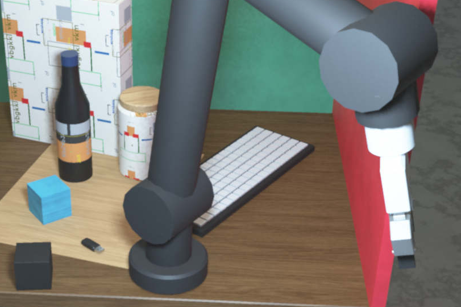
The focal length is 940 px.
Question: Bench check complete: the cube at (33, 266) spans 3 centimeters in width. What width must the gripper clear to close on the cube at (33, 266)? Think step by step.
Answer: Actual size ~ 3.0 cm (as stated)
There's nothing to calculate: the width is 3.0 cm.
